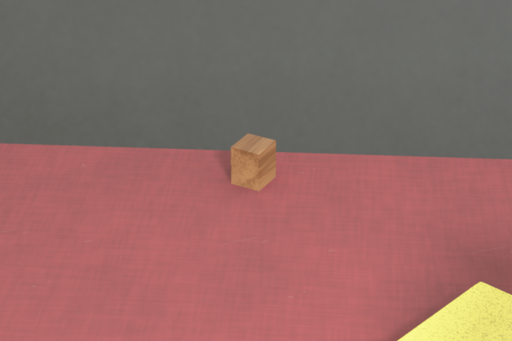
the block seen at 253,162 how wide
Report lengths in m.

~0.038 meters.

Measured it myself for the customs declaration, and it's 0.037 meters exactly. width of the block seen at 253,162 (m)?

0.037 meters.

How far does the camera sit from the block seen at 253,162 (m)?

~1.011 meters.

